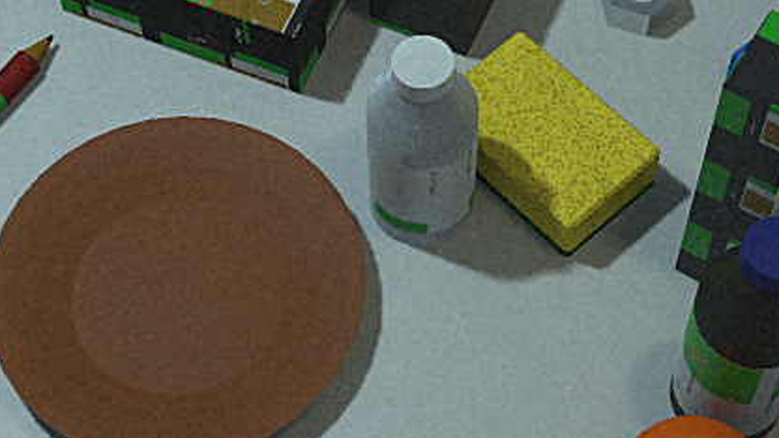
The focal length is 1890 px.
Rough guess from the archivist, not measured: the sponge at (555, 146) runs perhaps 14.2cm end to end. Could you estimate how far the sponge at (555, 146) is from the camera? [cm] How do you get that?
Real size ≈ 10.9 cm
Opposite edges: (469, 72), (620, 211)
Apparent size = √((620 − 469)² + (211 − 72)²) = 205 px
Depth = focal length × real size ÷ apparent size = 1890 × 10.9 ÷ 205 = 100.5 cm
